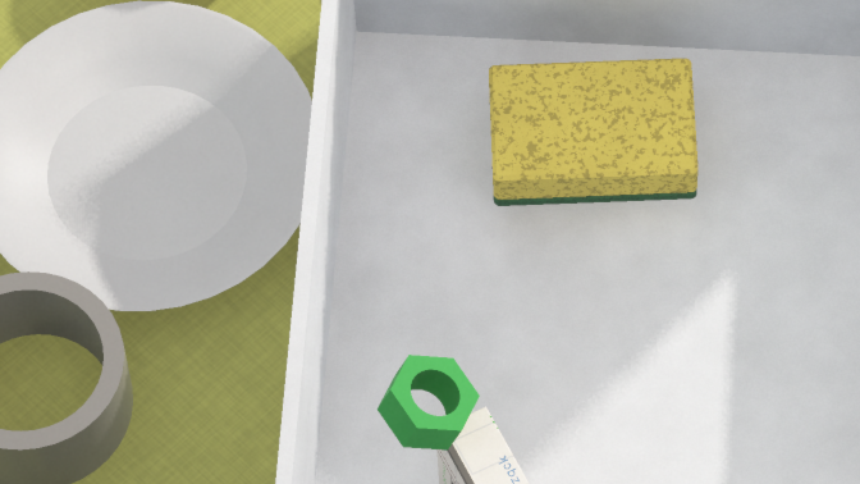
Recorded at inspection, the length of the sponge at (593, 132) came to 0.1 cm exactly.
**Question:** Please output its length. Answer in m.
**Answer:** About 0.1 metres, going by the photo. Is 0.1 cm a typo?

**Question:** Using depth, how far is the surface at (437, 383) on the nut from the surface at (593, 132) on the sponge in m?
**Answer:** 0.19 metres

